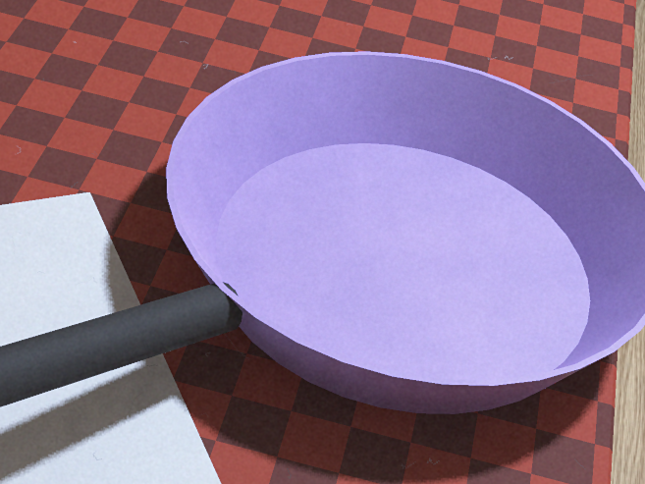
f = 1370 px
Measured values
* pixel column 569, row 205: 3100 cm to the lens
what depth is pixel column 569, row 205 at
That 3100 cm doesn't fit this picture. I'd estimate 70.8 cm.
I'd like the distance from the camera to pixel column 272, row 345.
58.9 cm
